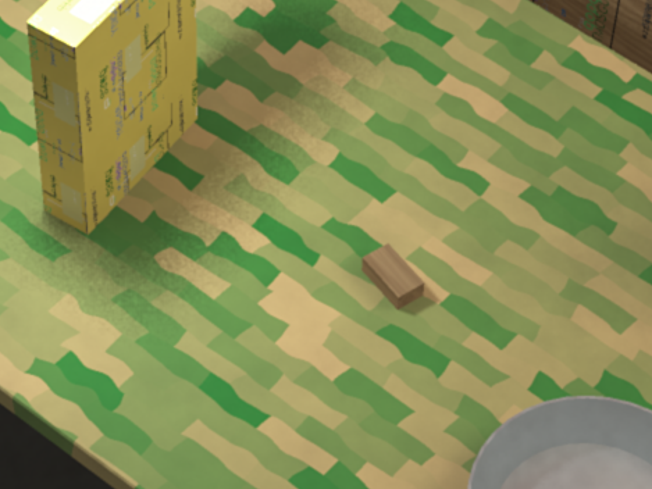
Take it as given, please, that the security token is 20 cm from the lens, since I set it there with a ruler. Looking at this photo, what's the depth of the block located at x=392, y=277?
246 cm.
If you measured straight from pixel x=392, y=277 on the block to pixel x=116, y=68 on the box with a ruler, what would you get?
35 cm.
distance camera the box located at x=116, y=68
238 cm.
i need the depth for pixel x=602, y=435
236 cm.
